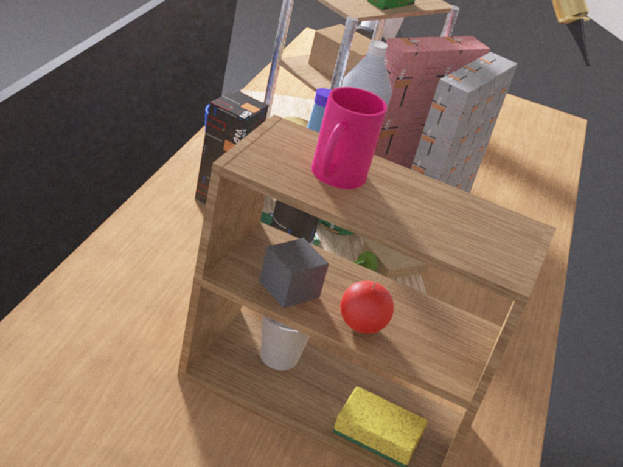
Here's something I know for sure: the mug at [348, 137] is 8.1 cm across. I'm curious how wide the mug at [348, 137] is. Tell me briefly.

Width-wise, the mug at [348, 137] comes in at 8.1 cm.

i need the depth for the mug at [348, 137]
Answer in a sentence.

The camera sees the mug at [348, 137] at a depth of 121.4 cm.

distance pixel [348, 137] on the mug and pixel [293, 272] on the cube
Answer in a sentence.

A straight line from pixel [348, 137] on the mug to pixel [293, 272] on the cube would be 22.2 cm long.

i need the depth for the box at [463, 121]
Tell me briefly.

The box at [463, 121] sits 181.9 cm from the camera.

